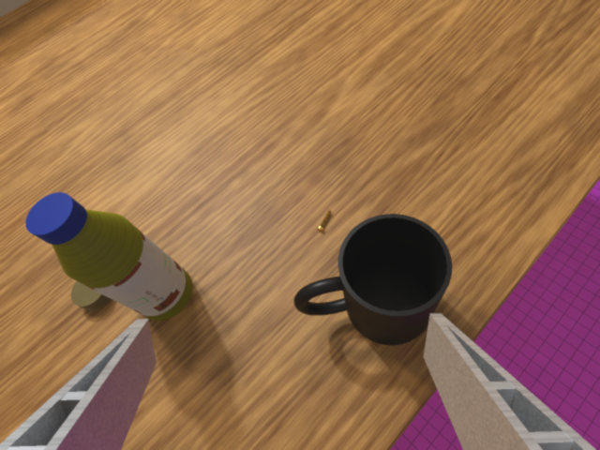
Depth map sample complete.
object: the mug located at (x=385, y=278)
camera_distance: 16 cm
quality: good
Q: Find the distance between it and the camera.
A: 16 cm
